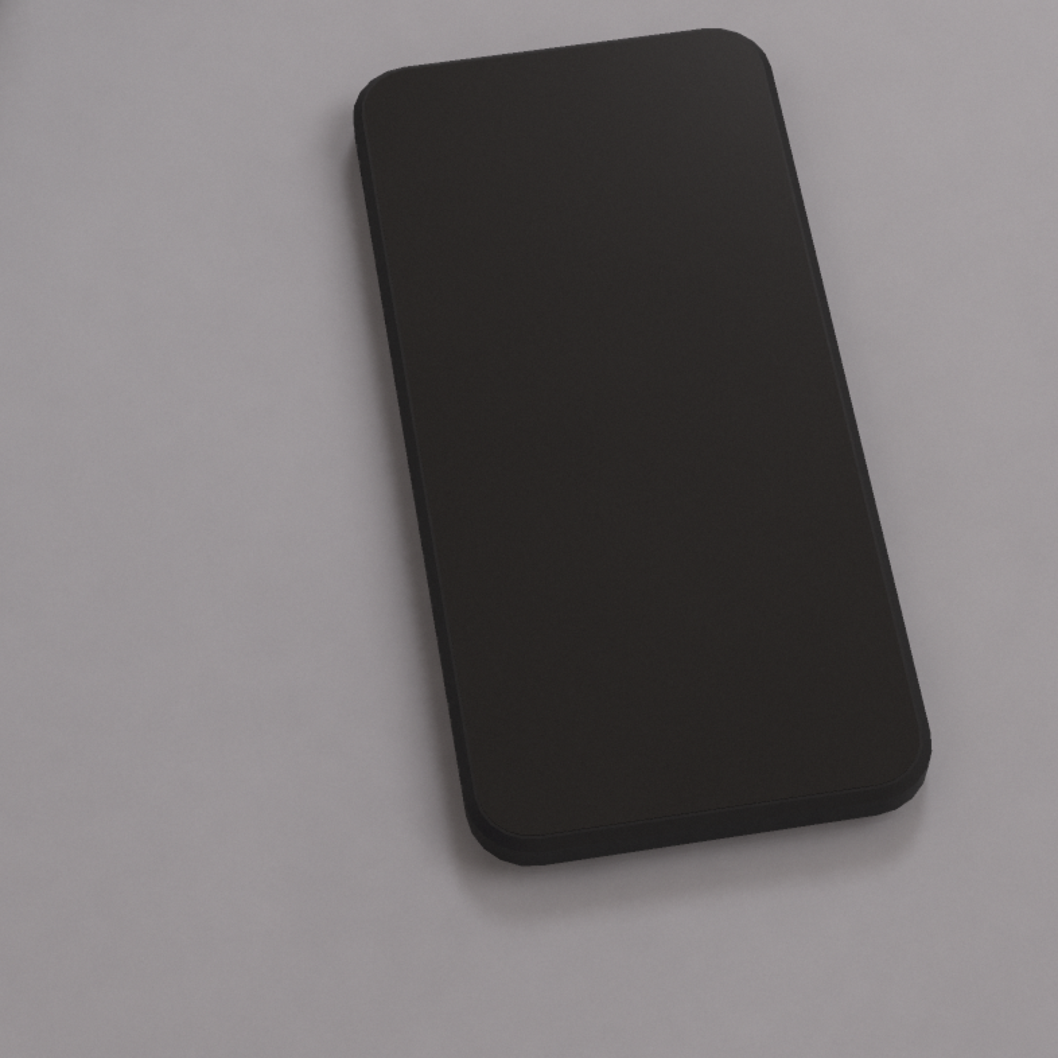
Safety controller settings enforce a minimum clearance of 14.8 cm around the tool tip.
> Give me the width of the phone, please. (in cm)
7.2
